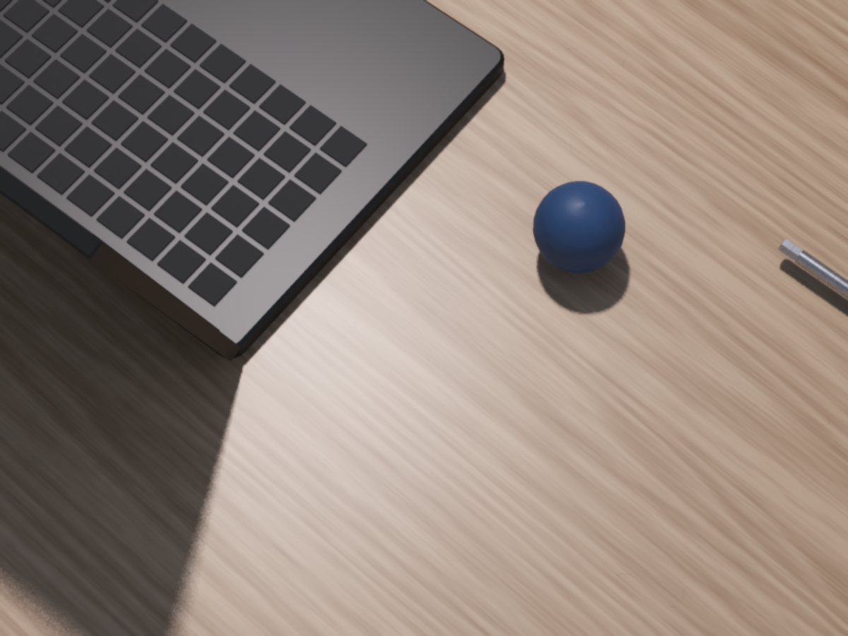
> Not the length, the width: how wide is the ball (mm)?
42
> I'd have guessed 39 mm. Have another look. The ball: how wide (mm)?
42
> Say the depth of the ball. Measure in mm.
950
